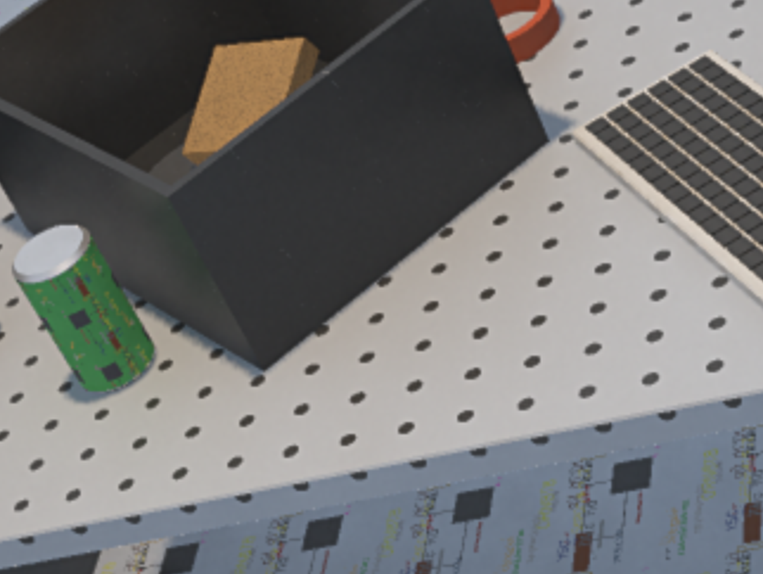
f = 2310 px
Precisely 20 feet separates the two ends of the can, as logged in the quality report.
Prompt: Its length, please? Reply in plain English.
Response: 20 feet can't be right. It looks like about 0.4 feet.

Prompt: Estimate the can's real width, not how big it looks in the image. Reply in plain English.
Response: Around 0.2 feet across.

